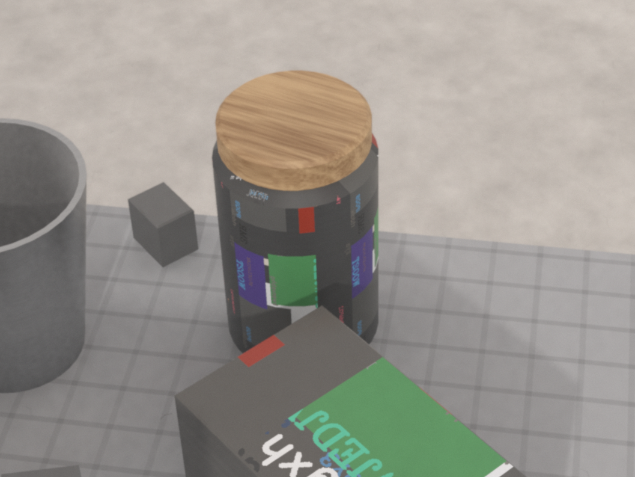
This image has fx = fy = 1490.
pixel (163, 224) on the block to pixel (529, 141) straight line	44.4 in
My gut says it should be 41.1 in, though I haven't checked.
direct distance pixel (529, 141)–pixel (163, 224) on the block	44.4 in
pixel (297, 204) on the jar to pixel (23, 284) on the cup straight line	4.6 in
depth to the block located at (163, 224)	27.2 in
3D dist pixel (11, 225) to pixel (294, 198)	6.2 in
